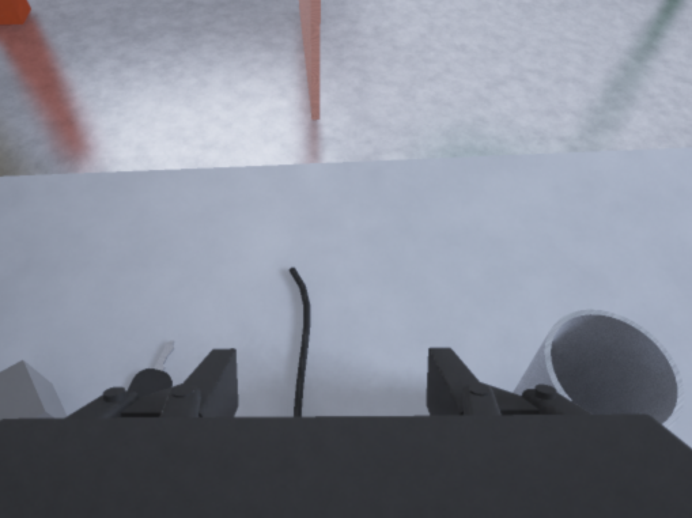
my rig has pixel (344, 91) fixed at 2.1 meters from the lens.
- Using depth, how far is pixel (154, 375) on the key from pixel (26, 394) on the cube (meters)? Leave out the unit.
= 0.082
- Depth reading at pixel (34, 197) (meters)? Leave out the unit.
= 0.466
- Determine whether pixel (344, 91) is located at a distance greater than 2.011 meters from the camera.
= yes
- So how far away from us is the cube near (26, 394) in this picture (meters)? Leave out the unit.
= 0.31
